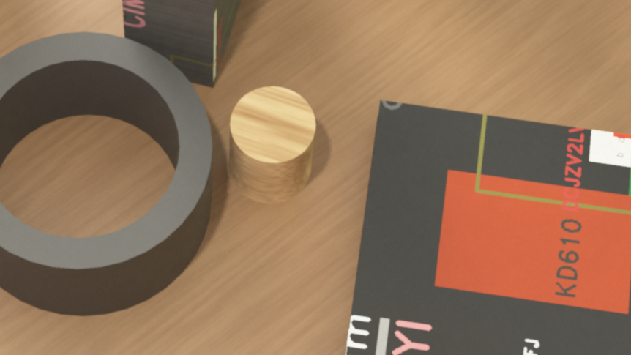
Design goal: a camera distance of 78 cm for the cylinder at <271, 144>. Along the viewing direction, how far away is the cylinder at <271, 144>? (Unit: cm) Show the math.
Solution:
Real size ≈ 3.2 cm
Endpoints: (230, 143), (312, 146)
Size in the image = √((312 - 230)² + (146 - 143)²) = 82 px
Focal length ≈ 2140 px
Distance from the camera = focal length · real size / size in the image = 2140 · 3.2 / 82 = 83.5 cm
